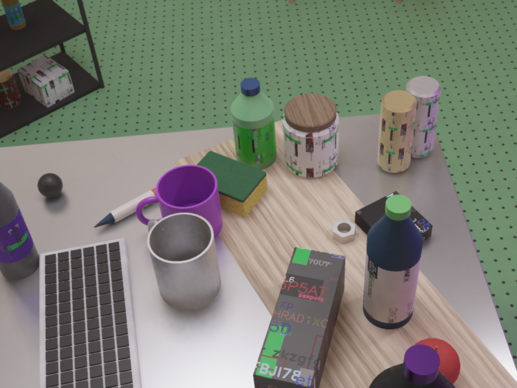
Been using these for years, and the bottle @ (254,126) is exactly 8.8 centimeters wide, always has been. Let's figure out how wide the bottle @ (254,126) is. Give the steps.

Actual size = 8.8 cm (your figure)
So the width is 8.8 cm.
